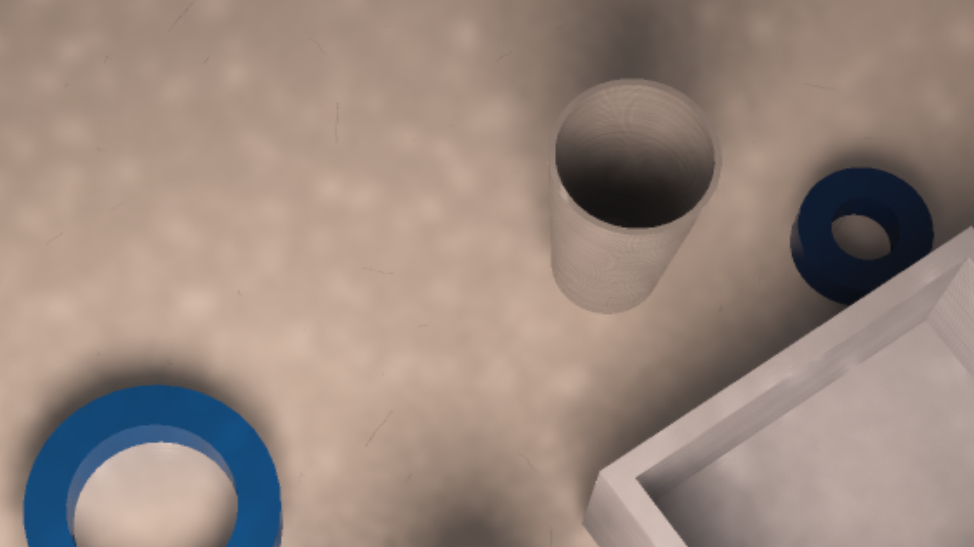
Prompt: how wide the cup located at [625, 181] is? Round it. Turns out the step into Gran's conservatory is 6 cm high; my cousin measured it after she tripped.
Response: Approximately 7 cm.

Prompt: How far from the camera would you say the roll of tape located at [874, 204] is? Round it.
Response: Approximately 95 cm.

